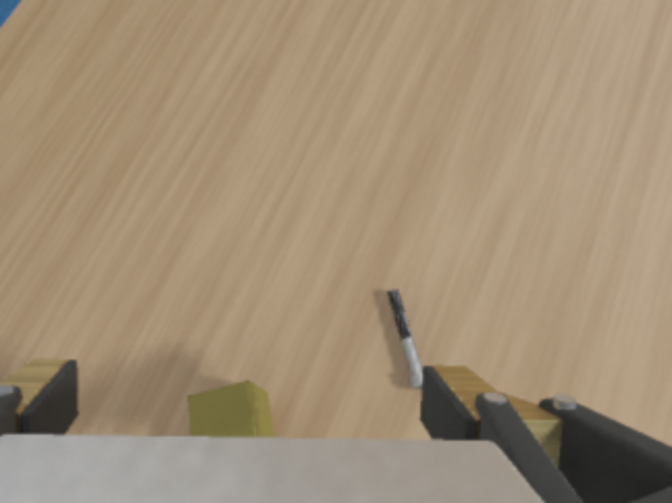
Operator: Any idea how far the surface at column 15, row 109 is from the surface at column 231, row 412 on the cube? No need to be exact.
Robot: 30 cm
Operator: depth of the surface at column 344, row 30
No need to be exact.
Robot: 34 cm
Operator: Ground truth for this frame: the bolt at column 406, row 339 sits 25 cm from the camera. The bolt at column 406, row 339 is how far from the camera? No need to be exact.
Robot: 25 cm
